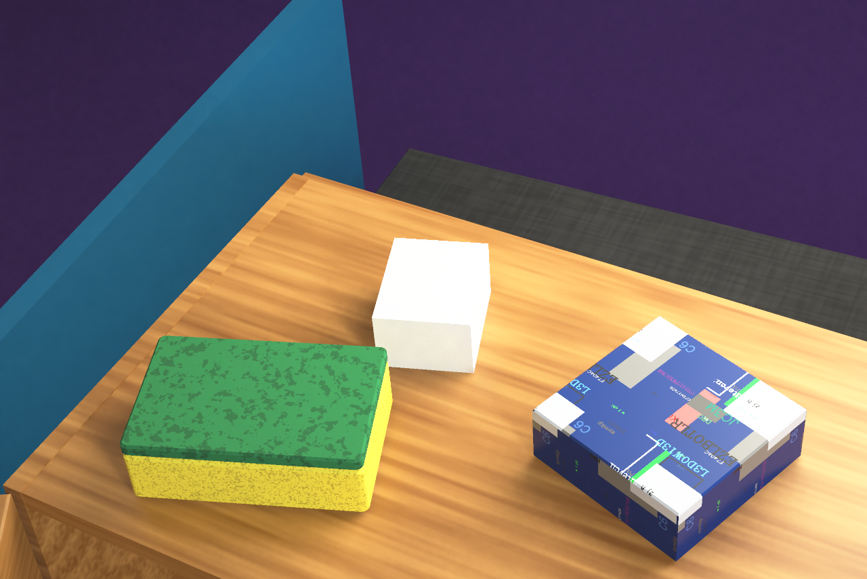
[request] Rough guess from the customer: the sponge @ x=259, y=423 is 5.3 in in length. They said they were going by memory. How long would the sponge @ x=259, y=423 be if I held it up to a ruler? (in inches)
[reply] 4 in
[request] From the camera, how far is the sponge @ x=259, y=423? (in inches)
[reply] 24.8 in
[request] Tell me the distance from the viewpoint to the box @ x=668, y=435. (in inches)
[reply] 24.3 in
